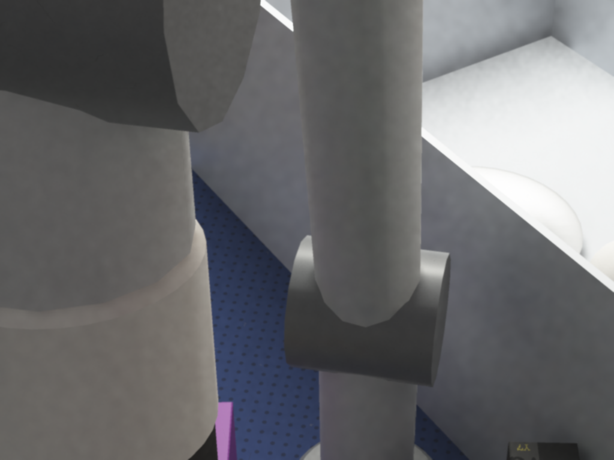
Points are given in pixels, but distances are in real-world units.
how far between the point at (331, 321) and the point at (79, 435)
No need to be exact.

42 cm.

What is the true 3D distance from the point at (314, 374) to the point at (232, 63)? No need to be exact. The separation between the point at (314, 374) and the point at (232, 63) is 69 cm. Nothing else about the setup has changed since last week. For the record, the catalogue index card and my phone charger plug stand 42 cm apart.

69 cm.

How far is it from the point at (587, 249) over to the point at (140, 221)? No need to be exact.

81 cm.

